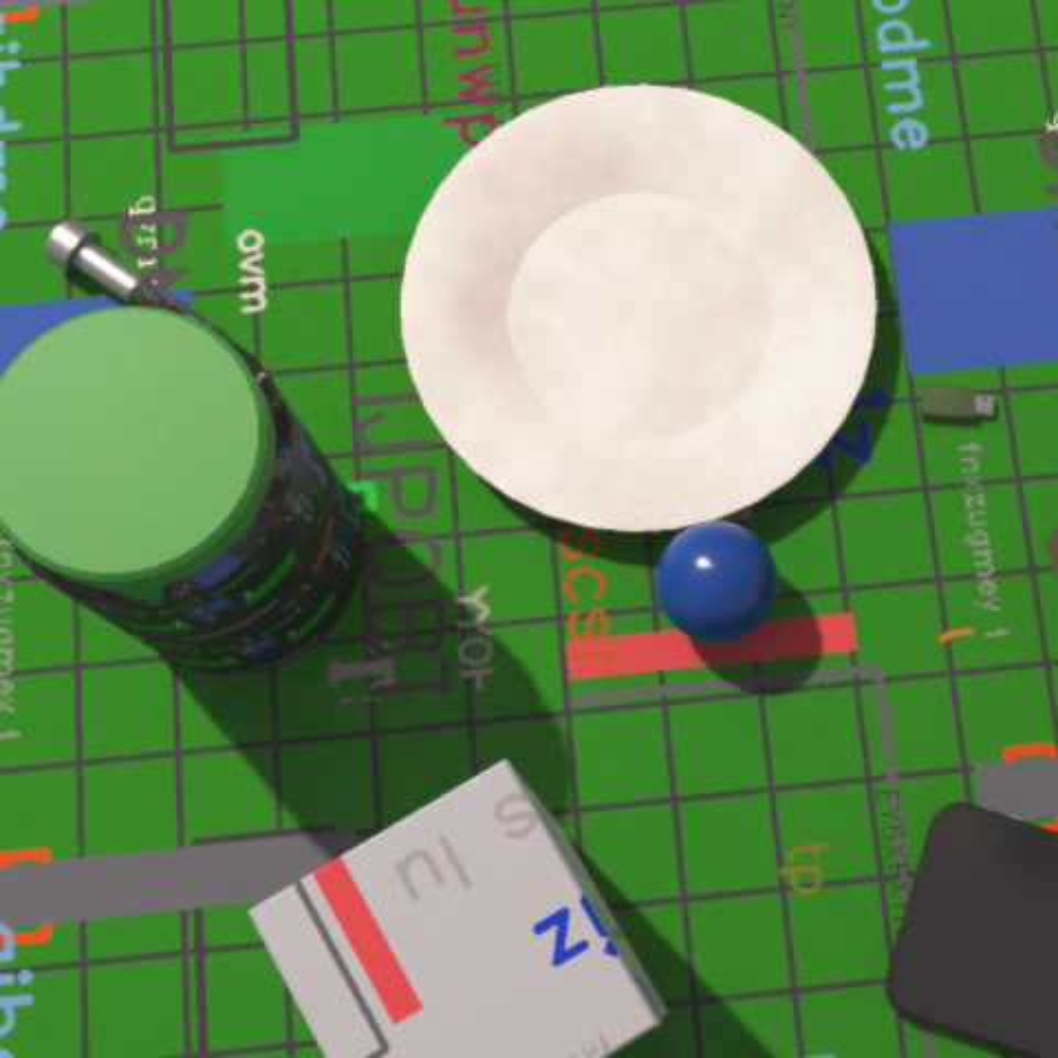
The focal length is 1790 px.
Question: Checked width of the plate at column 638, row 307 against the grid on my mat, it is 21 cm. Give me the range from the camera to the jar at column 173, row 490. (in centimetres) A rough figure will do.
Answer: 62 cm from the camera.

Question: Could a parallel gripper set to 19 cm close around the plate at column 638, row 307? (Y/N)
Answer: N

